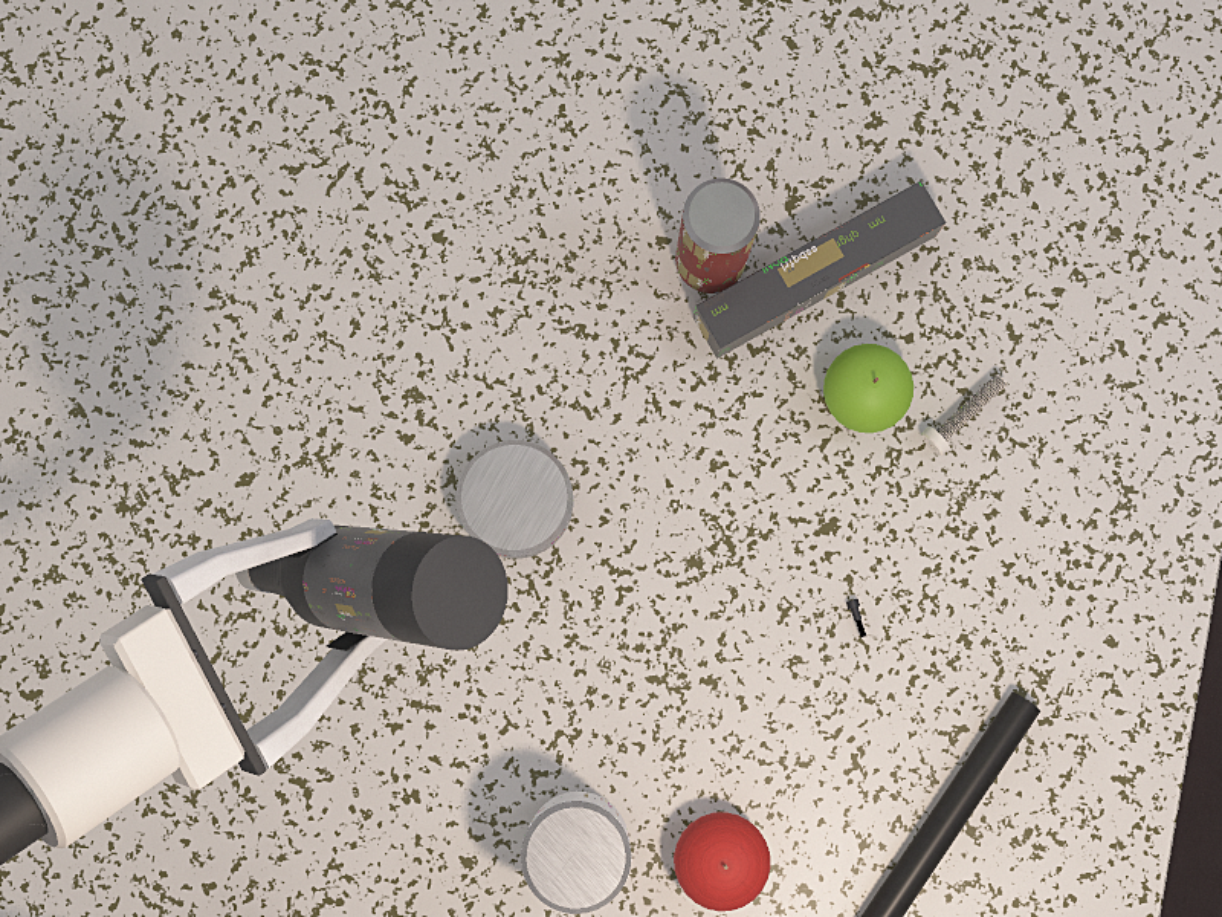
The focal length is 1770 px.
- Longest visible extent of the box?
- 19.6 cm
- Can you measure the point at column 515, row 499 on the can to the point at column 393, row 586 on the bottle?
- 36.8 cm
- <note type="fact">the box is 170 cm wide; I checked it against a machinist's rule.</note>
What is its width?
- Roughly 4.1 cm. The 170 cm figure must have the wrong number or unit.
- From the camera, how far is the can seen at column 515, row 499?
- 128.2 cm
